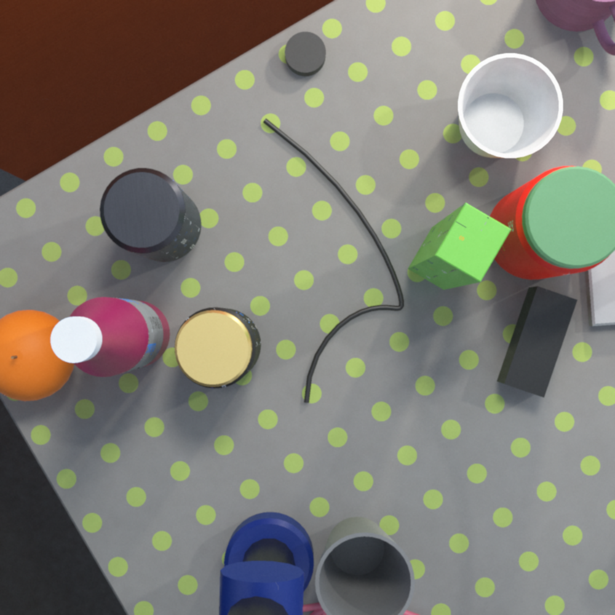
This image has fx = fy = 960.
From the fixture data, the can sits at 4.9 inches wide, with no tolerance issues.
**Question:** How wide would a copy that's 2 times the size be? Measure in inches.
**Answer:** 9.8 inches.

